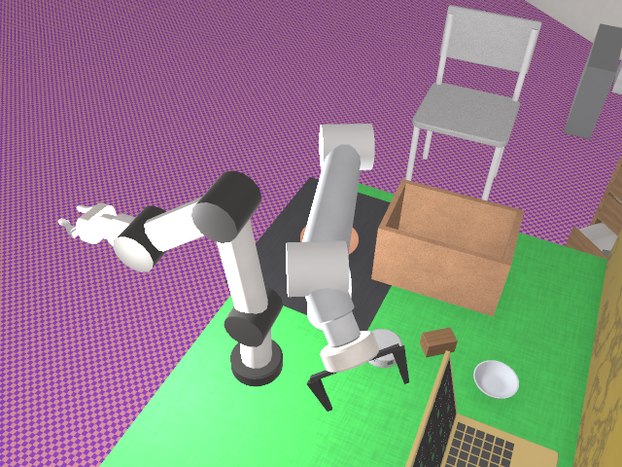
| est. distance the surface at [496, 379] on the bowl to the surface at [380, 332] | 0.26 metres |
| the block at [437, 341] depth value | 1.32 metres |
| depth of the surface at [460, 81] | 4.03 metres |
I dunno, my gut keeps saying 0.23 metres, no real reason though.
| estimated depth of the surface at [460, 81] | 4.03 metres |
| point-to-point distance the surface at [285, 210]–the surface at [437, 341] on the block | 0.59 metres |
